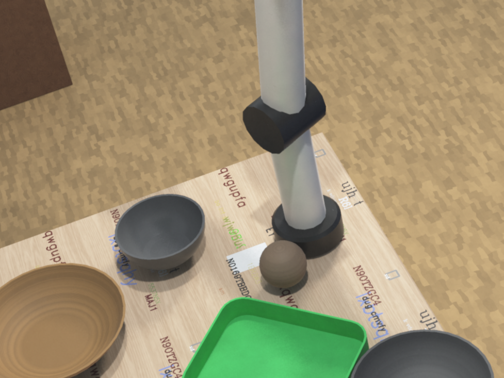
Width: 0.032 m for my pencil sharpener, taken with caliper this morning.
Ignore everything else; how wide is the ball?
0.05 m
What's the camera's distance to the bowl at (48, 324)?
1.7 m
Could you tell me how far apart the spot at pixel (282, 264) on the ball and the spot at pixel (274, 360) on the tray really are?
0.12 m
